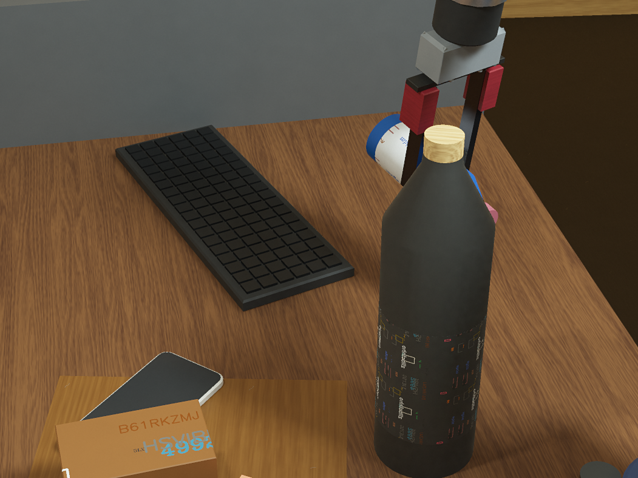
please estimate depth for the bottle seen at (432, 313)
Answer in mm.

around 940 mm

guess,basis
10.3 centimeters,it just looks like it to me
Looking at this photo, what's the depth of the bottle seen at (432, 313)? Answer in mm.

around 940 mm

